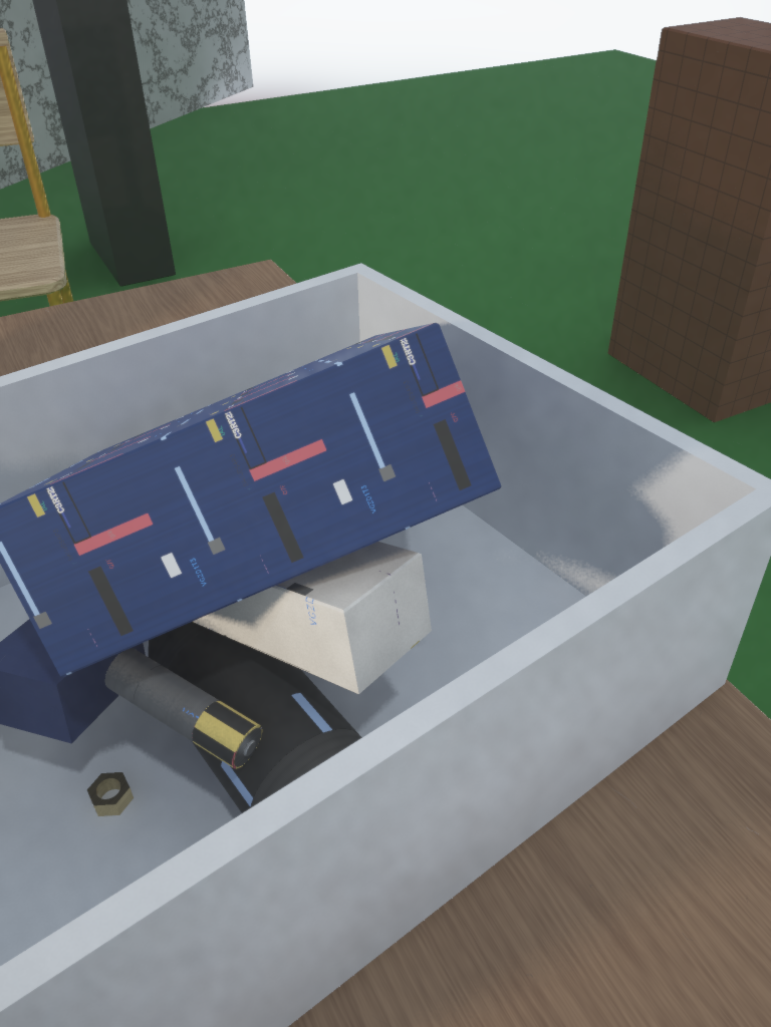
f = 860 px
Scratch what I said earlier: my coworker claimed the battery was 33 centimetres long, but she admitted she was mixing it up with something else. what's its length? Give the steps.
Distance from the camera: about 33.1 cm
Opposite edges: (112, 663), (254, 751)
Apparent size = sqrt((254 - 112)^2 + (751 - 663)^2) = 167 px
True size = distance from the camera * apparent size / focal length = 33.1 * 167 / 860 = 6.4 cm
